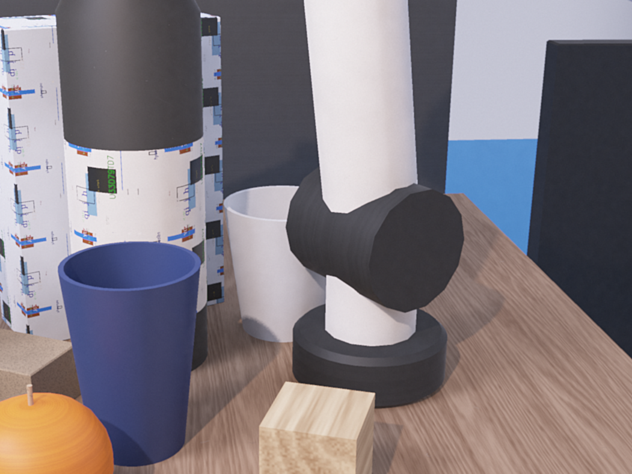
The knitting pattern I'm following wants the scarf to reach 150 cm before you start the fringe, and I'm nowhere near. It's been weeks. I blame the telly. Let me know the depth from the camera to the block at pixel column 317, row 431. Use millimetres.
489mm.
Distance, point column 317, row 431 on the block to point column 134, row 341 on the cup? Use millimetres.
107mm.
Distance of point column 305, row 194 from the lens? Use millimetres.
624mm.
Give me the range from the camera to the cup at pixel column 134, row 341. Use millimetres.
513mm.
